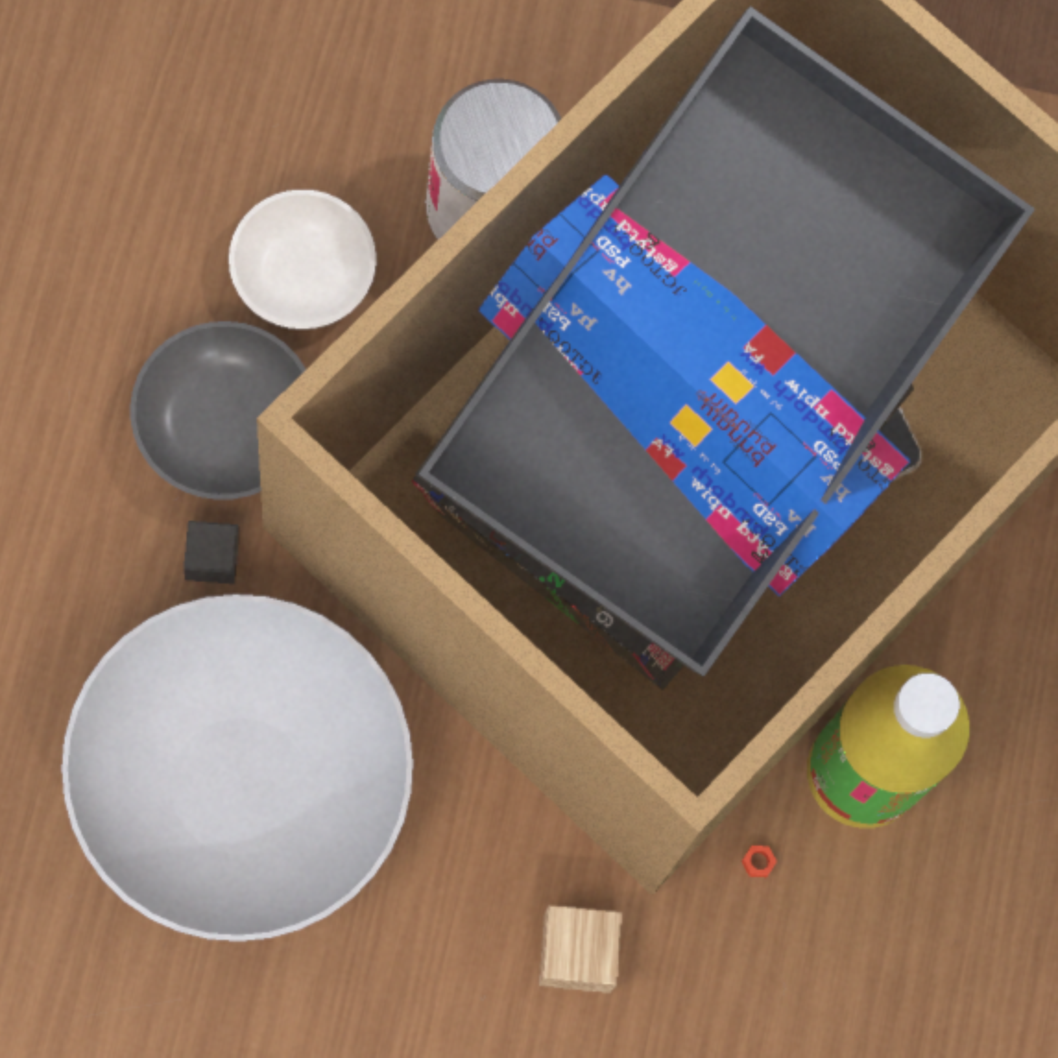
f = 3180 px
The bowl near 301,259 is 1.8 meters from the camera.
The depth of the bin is 1.6 meters.
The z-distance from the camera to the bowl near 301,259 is 1.8 meters.
